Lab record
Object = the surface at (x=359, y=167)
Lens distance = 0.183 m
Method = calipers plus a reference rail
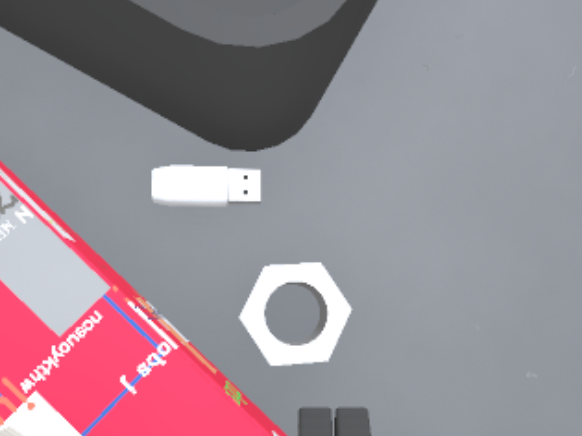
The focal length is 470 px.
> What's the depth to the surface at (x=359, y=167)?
0.183 m
